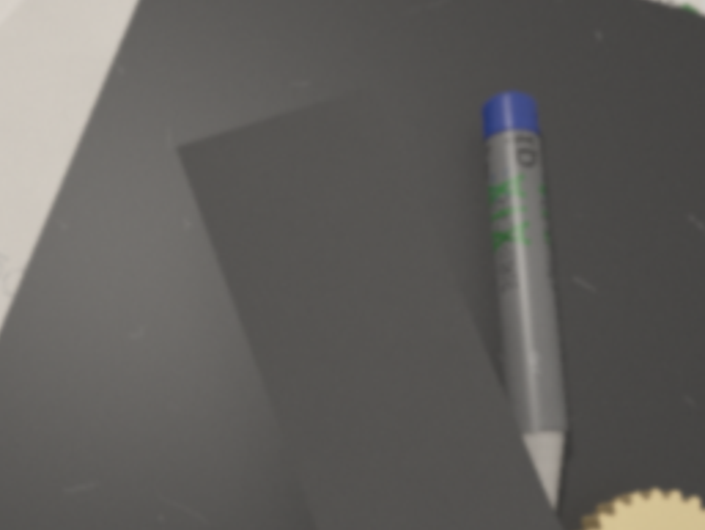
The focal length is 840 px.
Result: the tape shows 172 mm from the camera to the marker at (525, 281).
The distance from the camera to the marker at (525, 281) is 172 mm.
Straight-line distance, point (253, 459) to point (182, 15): 105 mm.
